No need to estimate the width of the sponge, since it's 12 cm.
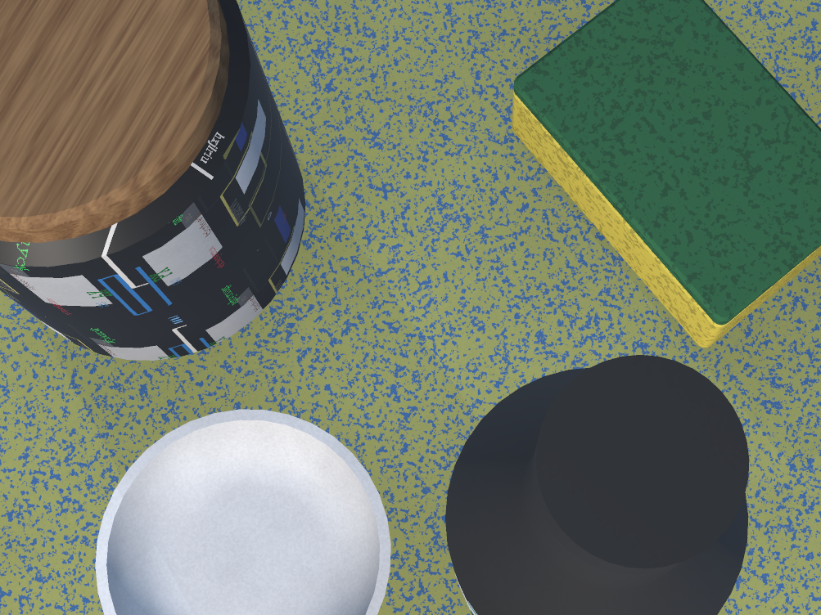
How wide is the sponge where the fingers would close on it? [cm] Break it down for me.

True size ≈ 12.0 cm (as stated)
No estimate is needed, so the answer is 12.0 cm.
